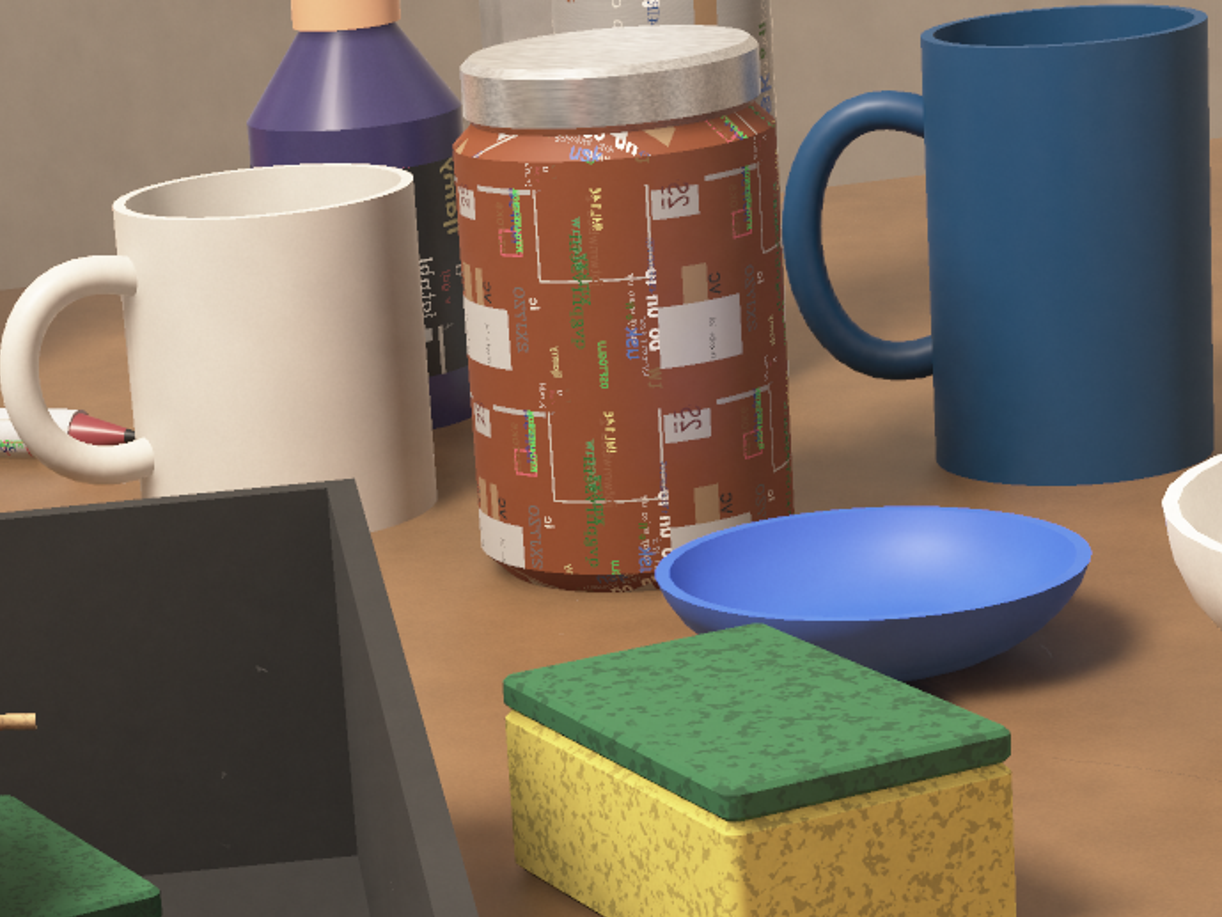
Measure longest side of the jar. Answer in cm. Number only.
13.1
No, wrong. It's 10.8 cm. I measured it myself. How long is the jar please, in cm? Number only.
10.8
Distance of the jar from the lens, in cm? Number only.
73.5
